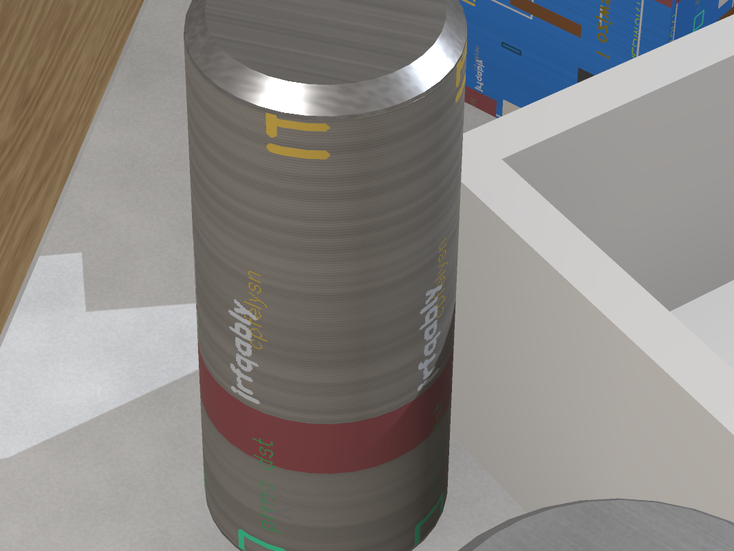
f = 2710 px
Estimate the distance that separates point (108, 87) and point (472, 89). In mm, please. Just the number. 95
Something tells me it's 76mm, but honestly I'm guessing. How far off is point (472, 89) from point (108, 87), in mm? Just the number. 95
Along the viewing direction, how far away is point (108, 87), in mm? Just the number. 701
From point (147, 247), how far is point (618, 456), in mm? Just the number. 155
